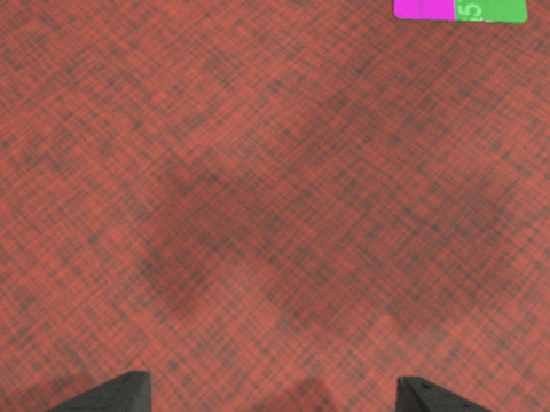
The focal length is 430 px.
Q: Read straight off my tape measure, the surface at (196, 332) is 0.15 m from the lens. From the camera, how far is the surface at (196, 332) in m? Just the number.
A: 0.15
